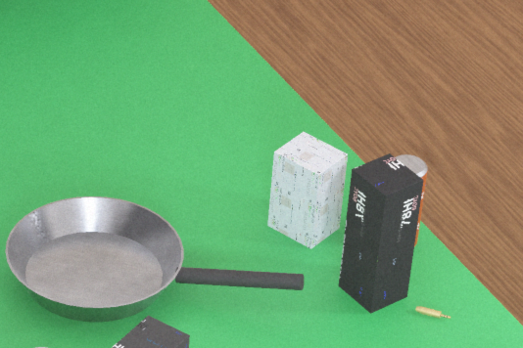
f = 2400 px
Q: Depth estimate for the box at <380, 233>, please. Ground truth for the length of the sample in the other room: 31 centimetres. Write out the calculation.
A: Actual span ~ 21.7 cm
Edge pixels: (369, 311), (390, 154)
Span in pixels = sqrt((390 - 369)**2 + (311 - 154)**2) = 158 px
Depth = focal length * actual span / span in pixels = 2400 * 21.7 / 158 = 329.6 cm
